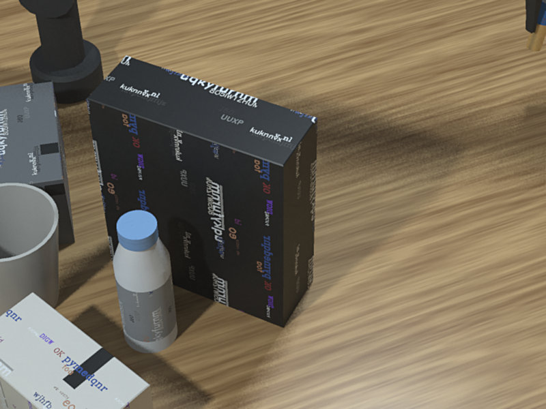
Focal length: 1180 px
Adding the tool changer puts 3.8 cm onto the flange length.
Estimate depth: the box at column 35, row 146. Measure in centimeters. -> 100.8 centimeters
